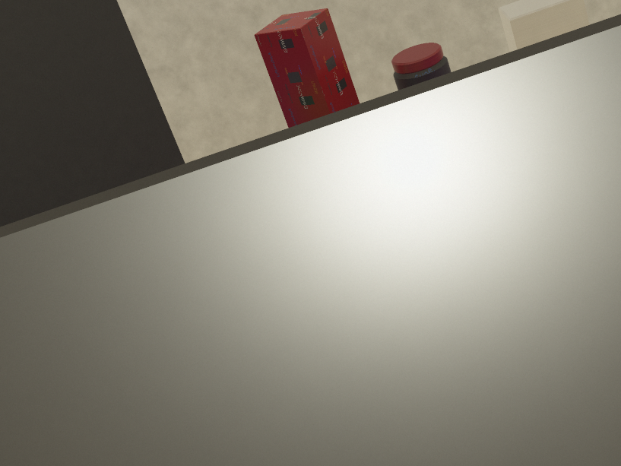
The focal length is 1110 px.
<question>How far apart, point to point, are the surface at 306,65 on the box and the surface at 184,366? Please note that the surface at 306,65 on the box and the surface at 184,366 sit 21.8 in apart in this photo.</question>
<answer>The stated value is 21.8 in.</answer>
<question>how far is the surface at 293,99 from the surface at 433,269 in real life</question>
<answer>It comes to 22.5 in.</answer>
